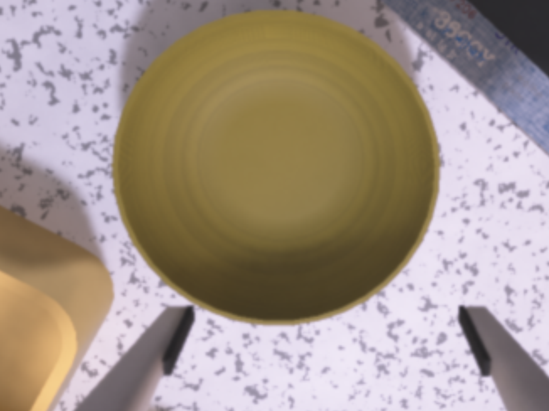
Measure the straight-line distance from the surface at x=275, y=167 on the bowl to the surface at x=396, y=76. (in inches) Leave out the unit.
3.4

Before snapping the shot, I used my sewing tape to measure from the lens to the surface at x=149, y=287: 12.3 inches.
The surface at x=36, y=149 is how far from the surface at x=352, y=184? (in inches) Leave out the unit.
7.1

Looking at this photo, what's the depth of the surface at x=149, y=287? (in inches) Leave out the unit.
12.3

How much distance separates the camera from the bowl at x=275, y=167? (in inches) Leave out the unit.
11

